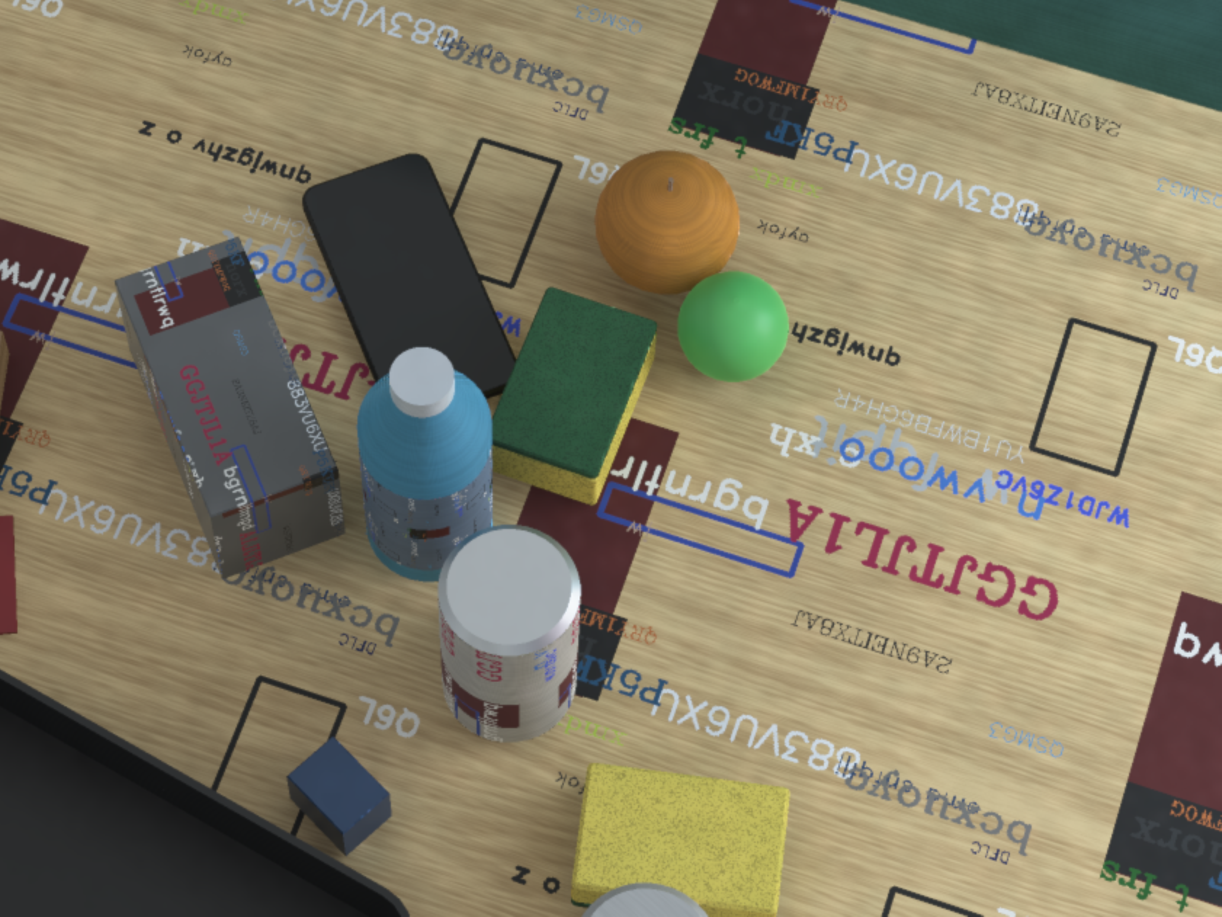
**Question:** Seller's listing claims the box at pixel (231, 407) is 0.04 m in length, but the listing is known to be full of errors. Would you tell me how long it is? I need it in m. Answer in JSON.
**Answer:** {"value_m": 0.16}

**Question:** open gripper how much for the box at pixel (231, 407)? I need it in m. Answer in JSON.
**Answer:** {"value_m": 0.07}

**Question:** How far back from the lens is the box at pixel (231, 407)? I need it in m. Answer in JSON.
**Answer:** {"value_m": 1.65}

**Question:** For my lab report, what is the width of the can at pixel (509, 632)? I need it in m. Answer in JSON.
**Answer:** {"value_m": 0.06}

